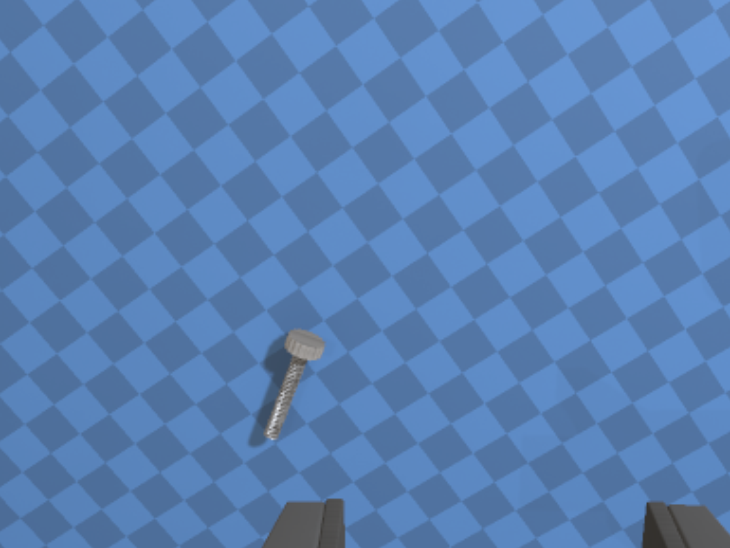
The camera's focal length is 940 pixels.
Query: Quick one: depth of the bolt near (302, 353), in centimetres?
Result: Approximately 23cm.
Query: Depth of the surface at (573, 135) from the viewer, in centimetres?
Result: Somewhere near 21.9cm.
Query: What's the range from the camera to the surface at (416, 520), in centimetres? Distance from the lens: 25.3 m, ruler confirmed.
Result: That 25.3 m doesn't fit this picture. I'd estimate 25.3cm.
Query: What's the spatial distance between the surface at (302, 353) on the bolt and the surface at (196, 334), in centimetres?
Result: approx 3cm
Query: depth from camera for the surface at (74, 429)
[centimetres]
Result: 25.1cm or so.
